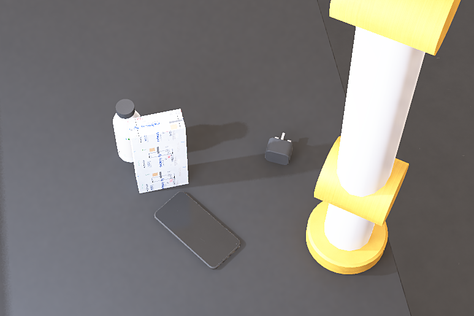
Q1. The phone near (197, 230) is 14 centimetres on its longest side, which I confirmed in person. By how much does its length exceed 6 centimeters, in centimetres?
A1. That would be 8 centimeters.

